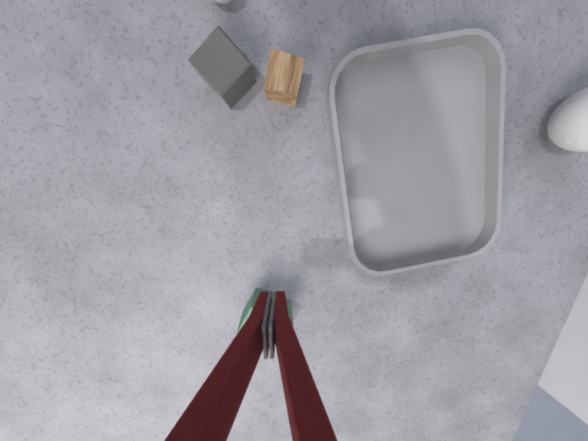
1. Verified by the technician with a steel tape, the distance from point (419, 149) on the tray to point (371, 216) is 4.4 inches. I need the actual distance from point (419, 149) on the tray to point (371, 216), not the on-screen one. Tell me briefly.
Straight-line distance, point (419, 149) on the tray to point (371, 216): 4.4 inches.
